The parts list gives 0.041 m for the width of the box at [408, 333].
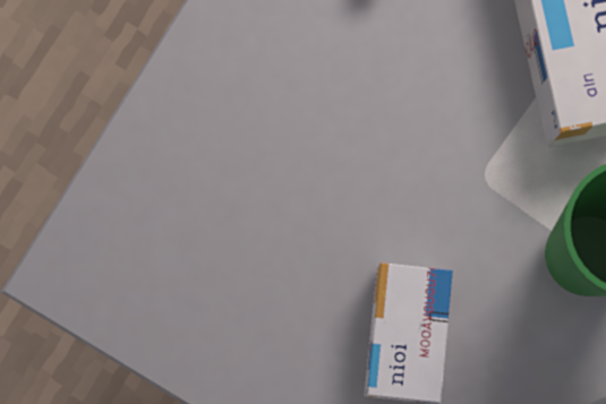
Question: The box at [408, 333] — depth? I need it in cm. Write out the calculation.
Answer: Physical size = 4.1 cm (your figure)
Edge pixels: (370, 329), (446, 337)
Size in the image = sqrt((446 - 370)**2 + (337 - 329)**2) = 76 px
Focal length ~ 1310 px
Depth = focal length * physical size / size in the image = 1310 * 4.1 / 76 = 70.7 cm
